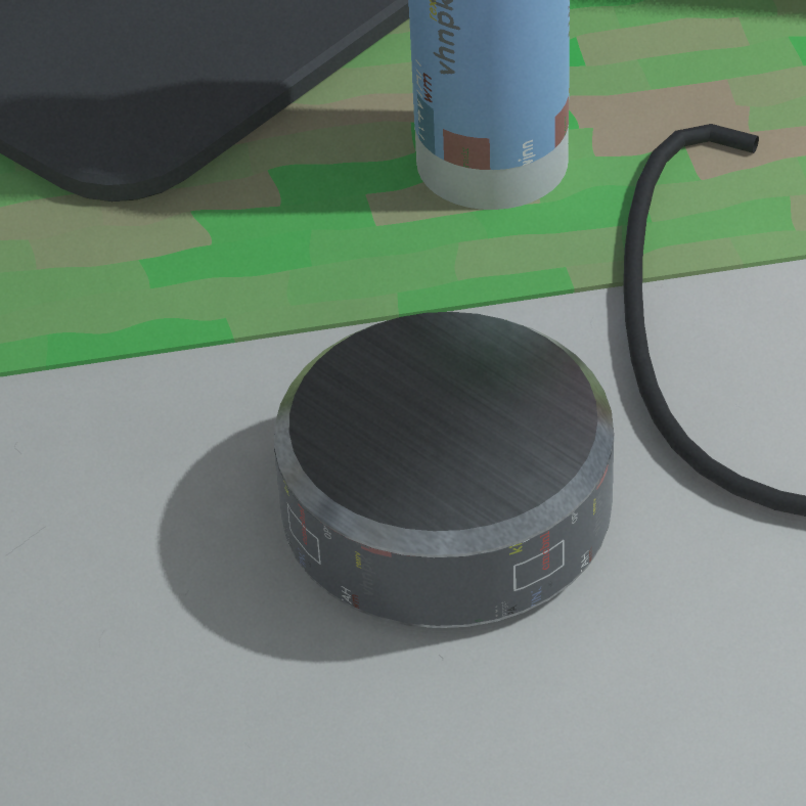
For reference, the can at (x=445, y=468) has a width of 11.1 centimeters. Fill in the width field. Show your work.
True span ≈ 11.1 cm (your figure)
There's nothing to calculate: the width is 11.1 cm.
